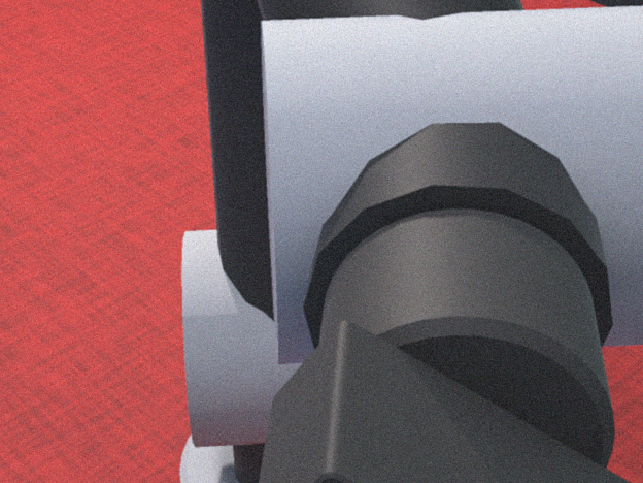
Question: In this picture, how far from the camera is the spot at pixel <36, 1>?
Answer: Roughly 1.223 m.

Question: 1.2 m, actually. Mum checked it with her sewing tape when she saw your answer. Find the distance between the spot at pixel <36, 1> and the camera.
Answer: 1.2 m.

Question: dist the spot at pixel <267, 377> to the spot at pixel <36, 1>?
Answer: Roughly 0.759 m.

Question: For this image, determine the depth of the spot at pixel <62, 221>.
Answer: Roughly 0.895 m.

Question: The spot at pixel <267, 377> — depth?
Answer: Roughly 0.552 m.

